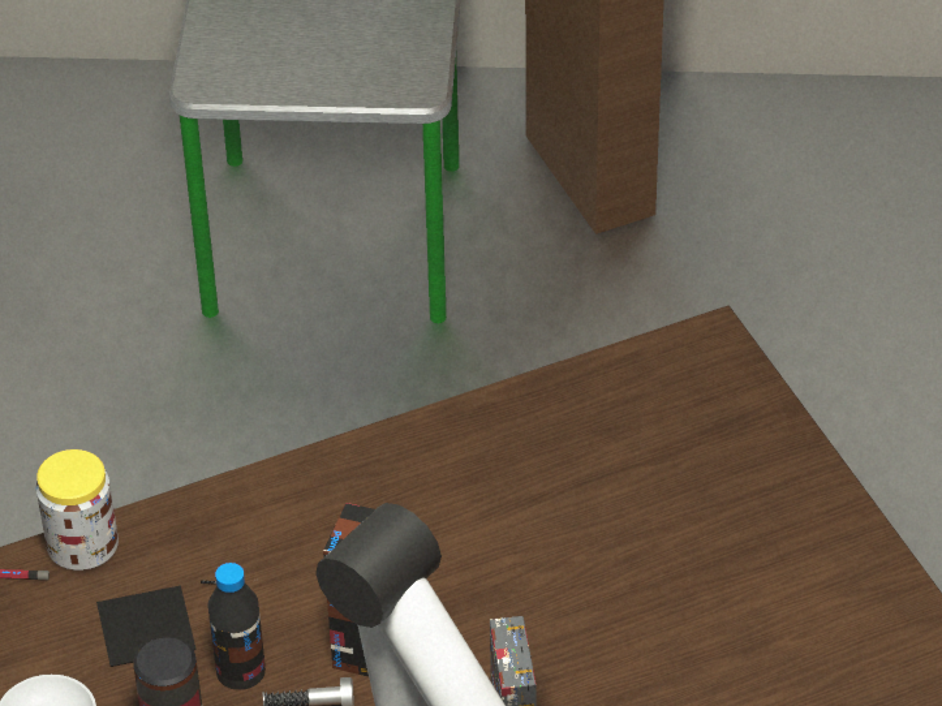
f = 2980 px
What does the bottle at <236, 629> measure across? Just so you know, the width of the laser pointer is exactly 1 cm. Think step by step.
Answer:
Distance ≈ 319.0 cm
Edge pixels: (212, 629), (260, 623)
Size in pixels = √((260 − 212)² + (629 − 623)²) = 48 px
True size = distance × size in pixels ÷ focal length = 319.0 × 48 ÷ 2980 = 5.1 cm
